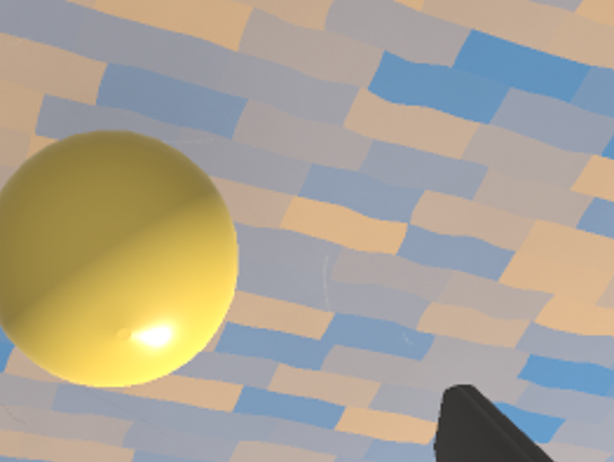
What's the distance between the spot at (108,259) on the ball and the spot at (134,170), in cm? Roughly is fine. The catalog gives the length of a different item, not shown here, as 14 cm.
2 cm
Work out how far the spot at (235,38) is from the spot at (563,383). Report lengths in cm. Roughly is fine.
19 cm
